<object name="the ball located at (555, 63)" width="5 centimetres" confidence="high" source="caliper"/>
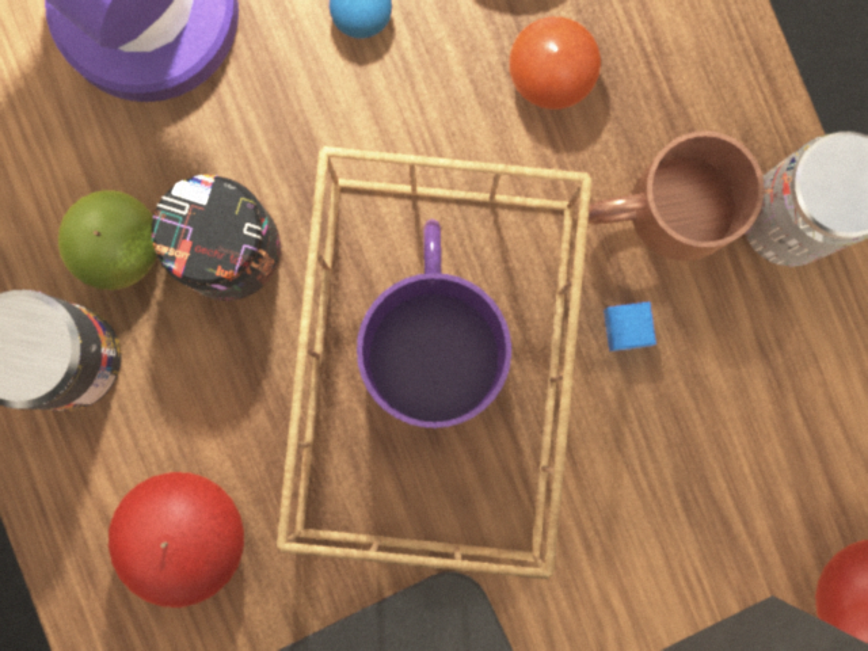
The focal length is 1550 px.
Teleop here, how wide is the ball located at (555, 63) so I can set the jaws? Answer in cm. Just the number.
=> 5
